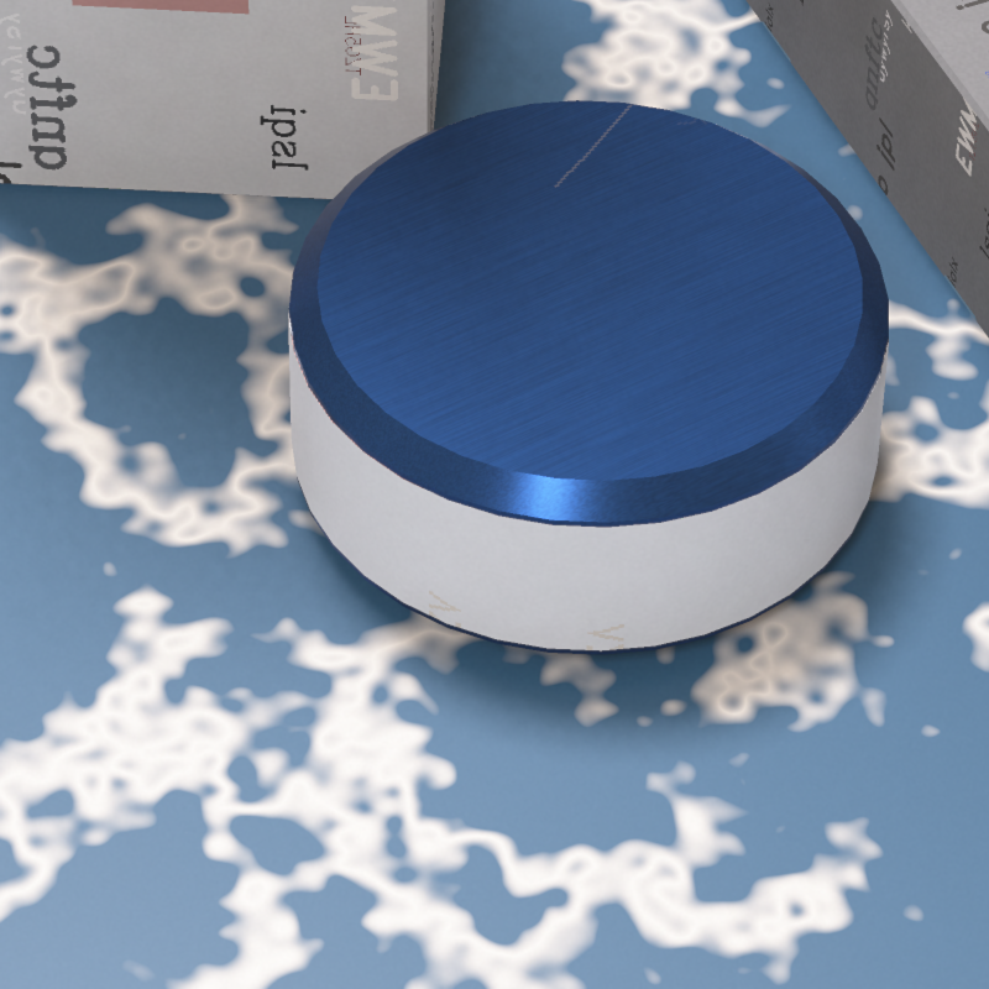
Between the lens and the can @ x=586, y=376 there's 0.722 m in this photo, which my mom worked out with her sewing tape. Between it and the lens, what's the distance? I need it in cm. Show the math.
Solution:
Distance: about 72.2 cm (from the question)
There's nothing to calculate: the depth is 72.2 cm.
